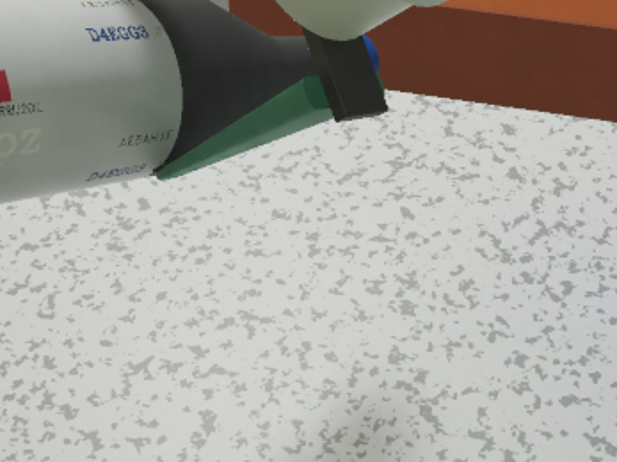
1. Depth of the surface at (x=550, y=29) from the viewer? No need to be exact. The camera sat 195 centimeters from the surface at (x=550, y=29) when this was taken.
The depth is 195 centimeters.
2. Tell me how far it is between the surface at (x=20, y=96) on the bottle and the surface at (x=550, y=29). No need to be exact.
I get 159 centimeters.
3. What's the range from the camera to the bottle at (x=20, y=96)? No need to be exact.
That's 47 centimeters.
